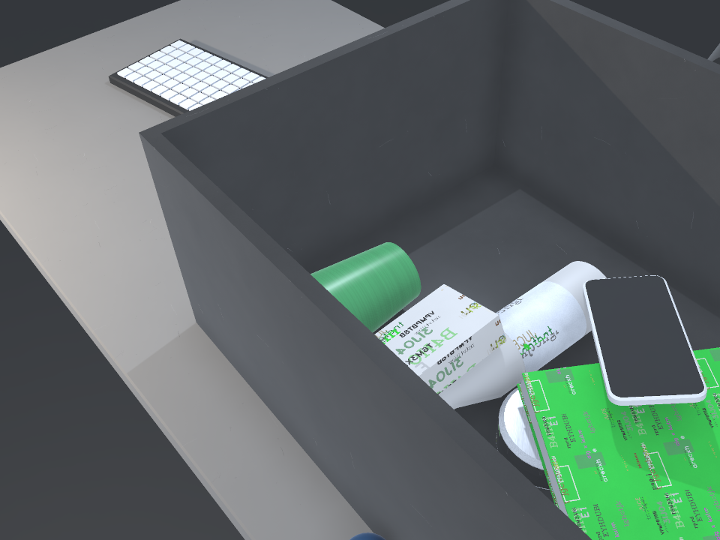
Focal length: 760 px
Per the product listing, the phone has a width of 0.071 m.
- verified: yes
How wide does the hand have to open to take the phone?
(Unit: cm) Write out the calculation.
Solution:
Physical size = 7.1 cm, as given
No estimate is needed, so the answer is 7.1 cm.
